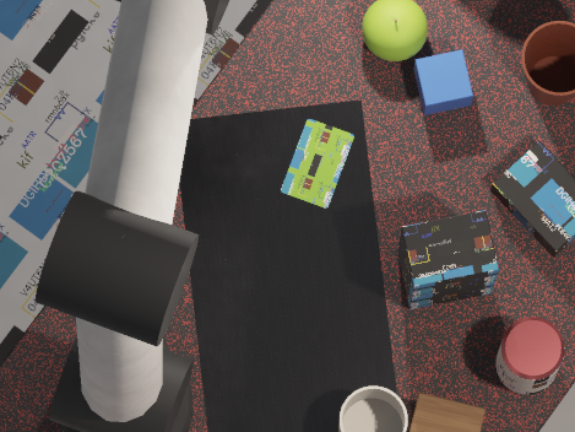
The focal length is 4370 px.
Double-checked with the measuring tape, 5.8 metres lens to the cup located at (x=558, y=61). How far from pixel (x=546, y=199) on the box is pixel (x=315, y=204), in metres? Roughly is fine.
0.3 metres
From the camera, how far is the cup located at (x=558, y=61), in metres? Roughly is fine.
5.8 metres
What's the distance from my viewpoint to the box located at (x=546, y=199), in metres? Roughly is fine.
5.7 metres
